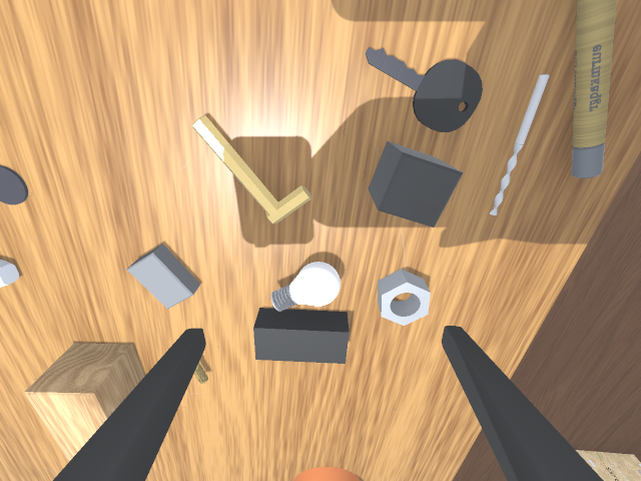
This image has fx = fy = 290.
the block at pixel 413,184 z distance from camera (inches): 4.4
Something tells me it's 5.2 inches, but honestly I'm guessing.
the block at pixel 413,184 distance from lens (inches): 4.4
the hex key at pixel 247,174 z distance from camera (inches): 5.4
